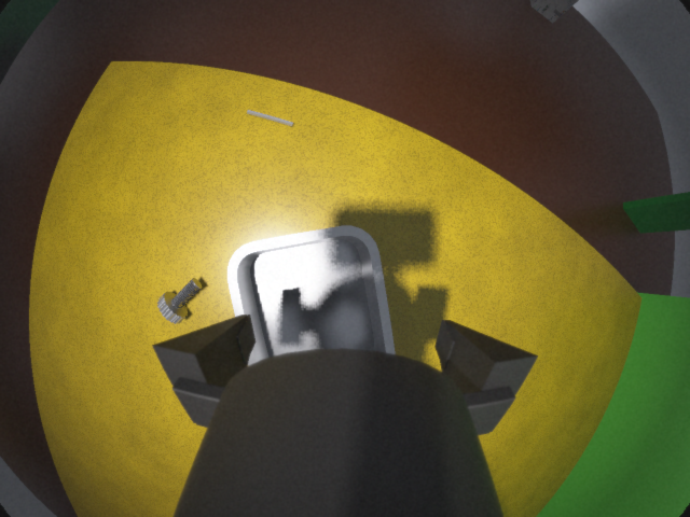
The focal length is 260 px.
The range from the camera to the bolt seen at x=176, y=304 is 19.1 cm.
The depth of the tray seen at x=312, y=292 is 22.1 cm.
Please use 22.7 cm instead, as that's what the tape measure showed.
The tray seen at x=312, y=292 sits 22.7 cm from the camera.
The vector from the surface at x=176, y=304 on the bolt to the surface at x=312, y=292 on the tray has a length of 12.4 cm.
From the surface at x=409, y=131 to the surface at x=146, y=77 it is 32.8 cm.
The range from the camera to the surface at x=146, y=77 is 20.3 cm.
